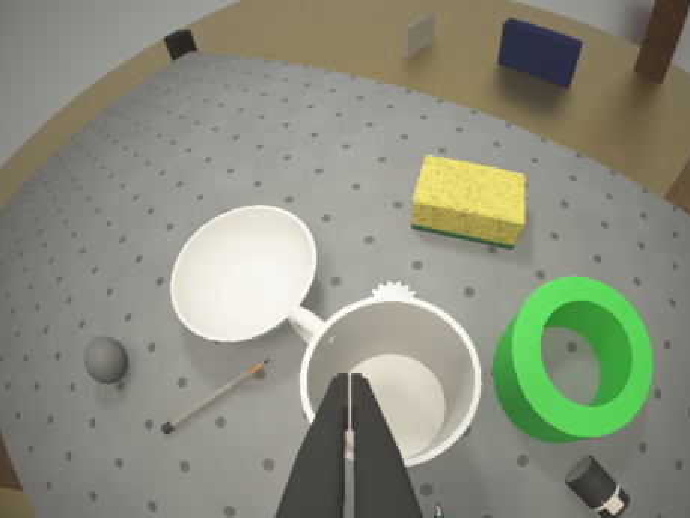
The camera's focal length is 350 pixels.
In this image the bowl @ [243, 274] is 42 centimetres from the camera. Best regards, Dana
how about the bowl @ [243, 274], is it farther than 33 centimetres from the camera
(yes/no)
Yes
